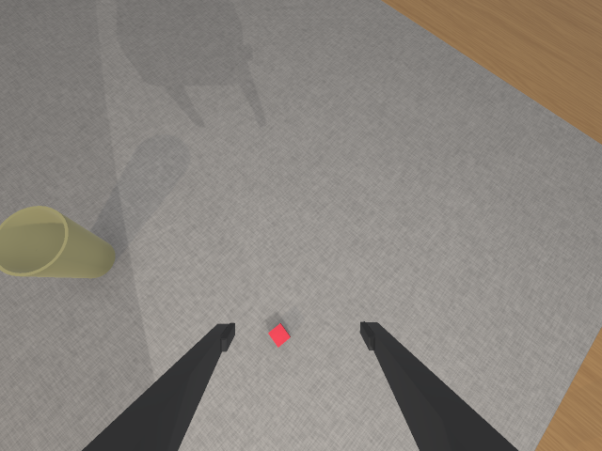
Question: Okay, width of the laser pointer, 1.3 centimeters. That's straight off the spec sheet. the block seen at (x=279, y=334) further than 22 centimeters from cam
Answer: yes

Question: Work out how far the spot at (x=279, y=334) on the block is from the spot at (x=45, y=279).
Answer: approx. 30.7 centimeters

